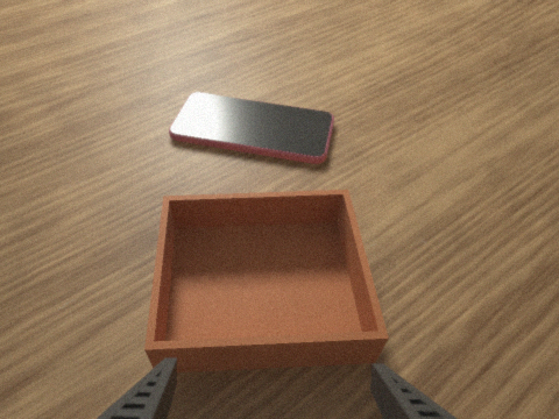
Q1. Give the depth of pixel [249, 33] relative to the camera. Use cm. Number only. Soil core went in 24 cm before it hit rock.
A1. 51.8

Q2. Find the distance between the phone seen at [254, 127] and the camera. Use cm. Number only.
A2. 38.5

